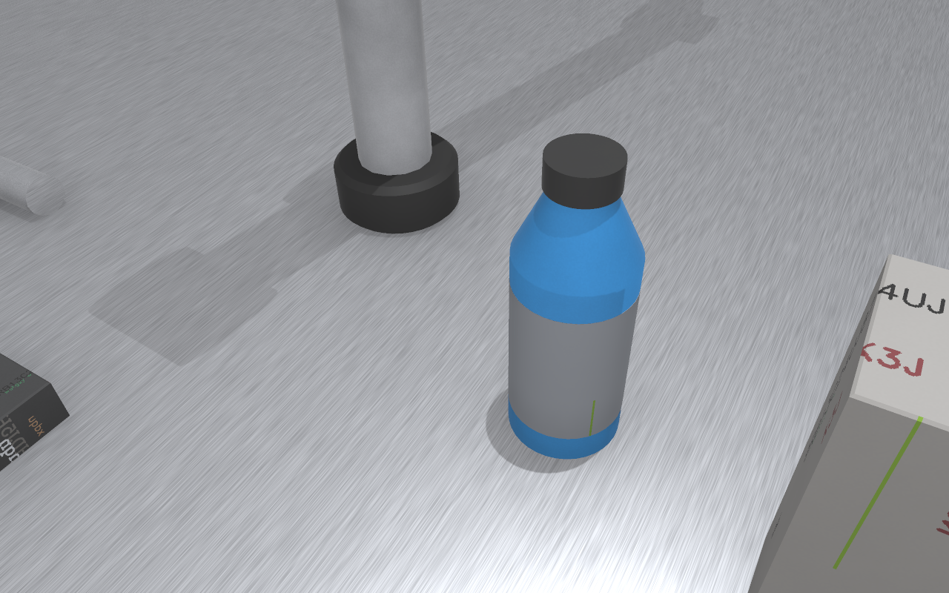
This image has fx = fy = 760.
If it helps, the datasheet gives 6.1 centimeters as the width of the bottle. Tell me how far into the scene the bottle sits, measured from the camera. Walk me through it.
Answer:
True size = 6.1 cm, as given
Edges: (508, 295), (638, 297)
Size in pixels = √((638 - 508)² + (297 - 295)²) = 130 px
Distance = focal length × true size / size in pixels = 760 × 6.1 / 130 = 35.7 cm
